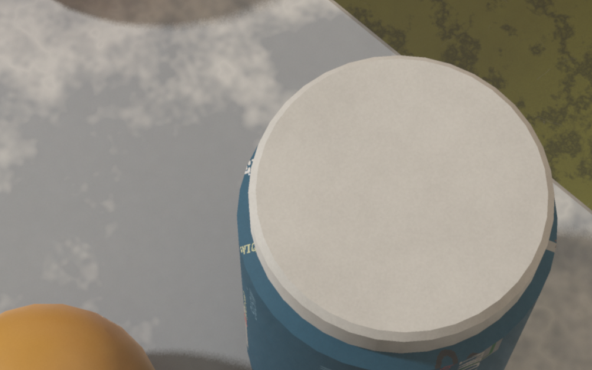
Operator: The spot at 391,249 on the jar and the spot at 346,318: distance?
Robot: ~22 millimetres
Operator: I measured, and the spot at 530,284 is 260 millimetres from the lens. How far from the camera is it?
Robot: 260 millimetres
